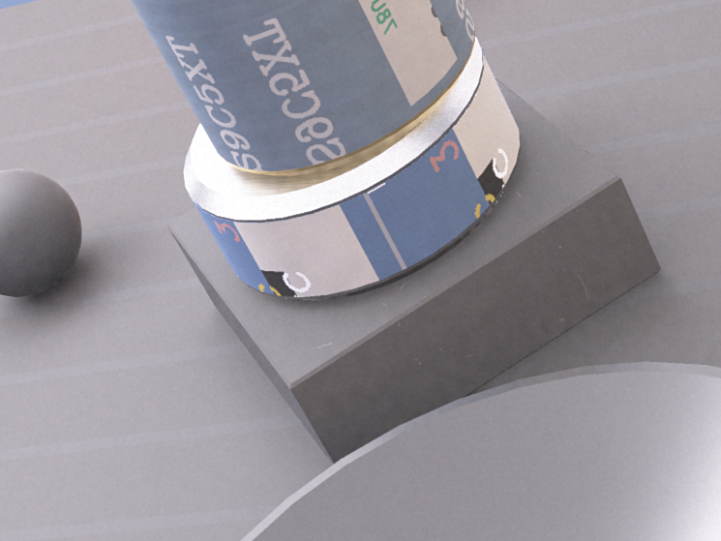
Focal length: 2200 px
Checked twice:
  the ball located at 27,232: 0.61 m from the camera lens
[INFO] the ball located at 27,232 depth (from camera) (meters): 0.61
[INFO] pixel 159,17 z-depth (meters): 0.48
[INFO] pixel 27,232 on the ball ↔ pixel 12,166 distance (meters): 0.096
